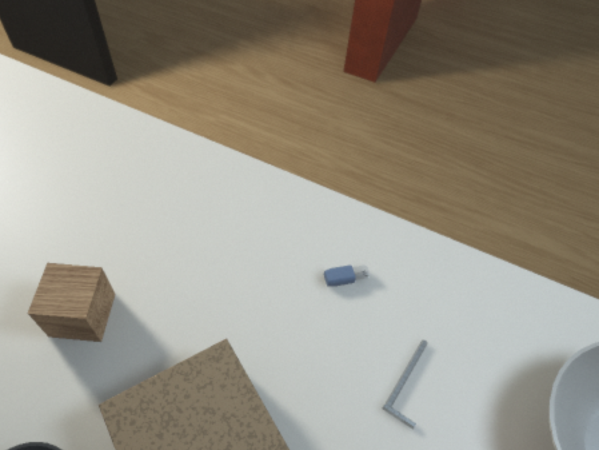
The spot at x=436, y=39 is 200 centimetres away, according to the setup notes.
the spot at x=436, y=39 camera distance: 200 centimetres
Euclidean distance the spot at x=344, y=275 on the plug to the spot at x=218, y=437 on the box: 22 centimetres
